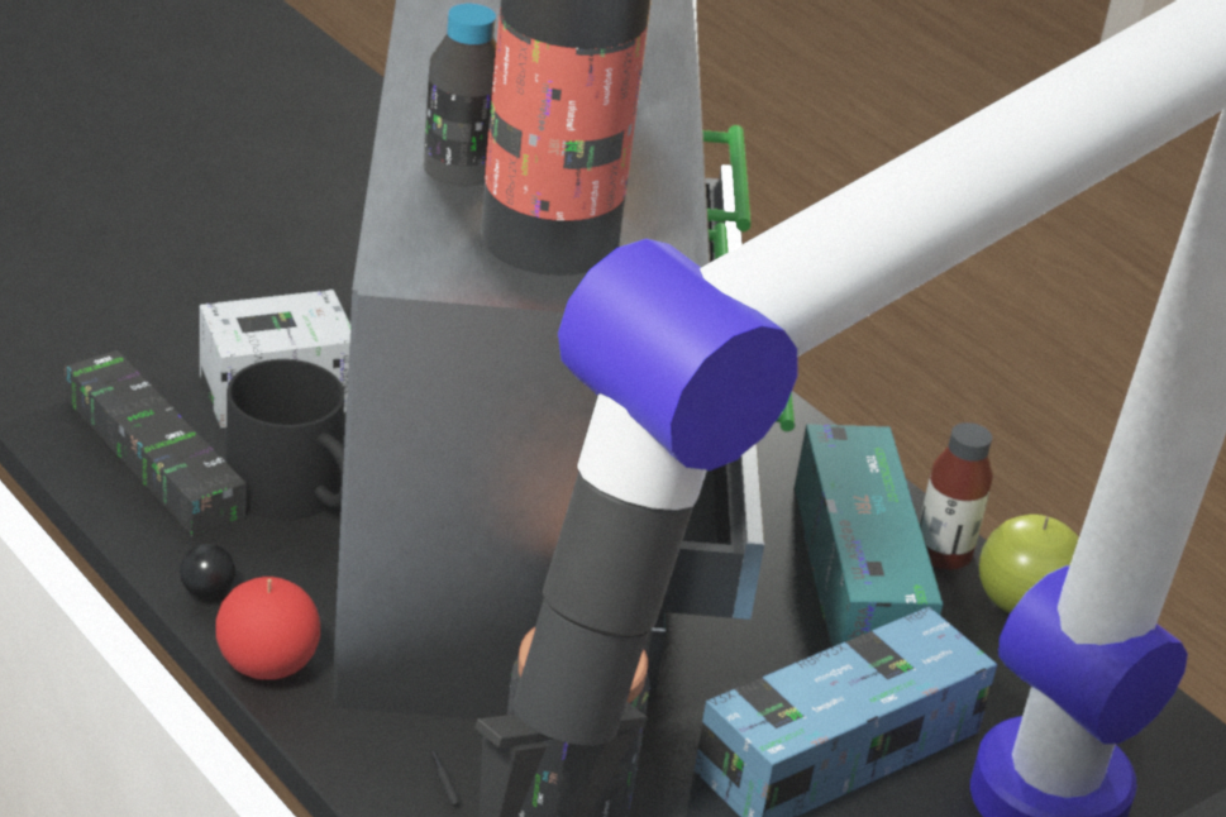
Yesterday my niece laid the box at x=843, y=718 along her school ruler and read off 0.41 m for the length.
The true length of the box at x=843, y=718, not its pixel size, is 0.41 m.
